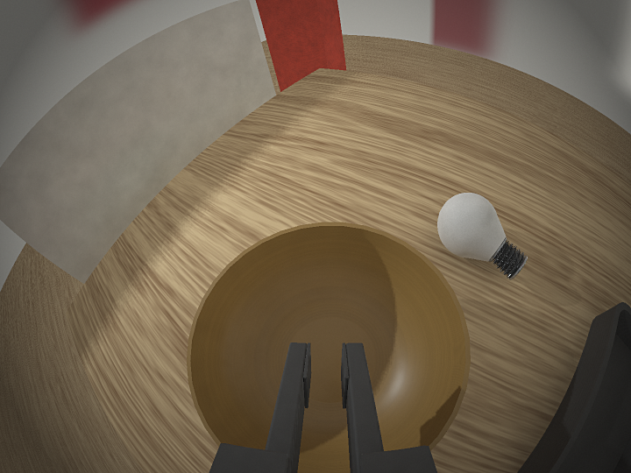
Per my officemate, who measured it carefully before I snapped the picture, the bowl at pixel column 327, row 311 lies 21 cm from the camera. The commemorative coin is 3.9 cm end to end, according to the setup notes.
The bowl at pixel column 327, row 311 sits 21 cm from the camera.
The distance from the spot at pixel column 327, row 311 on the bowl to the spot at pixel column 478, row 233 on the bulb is 14.3 cm.
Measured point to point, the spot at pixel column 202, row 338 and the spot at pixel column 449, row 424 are 16.8 cm apart.
